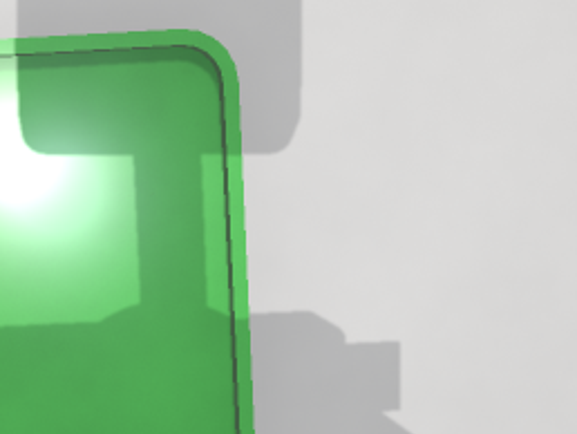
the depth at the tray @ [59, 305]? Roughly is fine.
approximately 43 cm
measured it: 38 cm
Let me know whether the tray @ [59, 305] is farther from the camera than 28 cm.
yes
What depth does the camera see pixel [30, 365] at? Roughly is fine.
approximately 38 cm
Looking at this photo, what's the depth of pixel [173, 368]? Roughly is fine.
approximately 39 cm
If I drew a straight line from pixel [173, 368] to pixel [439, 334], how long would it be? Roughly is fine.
approximately 10 cm
